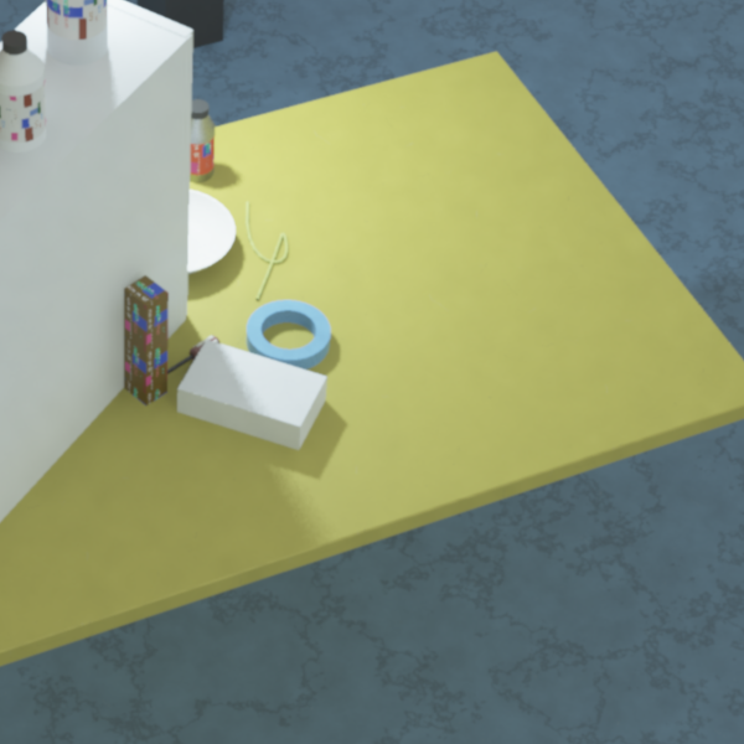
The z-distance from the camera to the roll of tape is 3.66 m.
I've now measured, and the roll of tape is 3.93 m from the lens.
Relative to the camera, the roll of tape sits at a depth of 3.93 m.
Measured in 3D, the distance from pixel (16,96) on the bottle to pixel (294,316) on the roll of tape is 0.76 m.
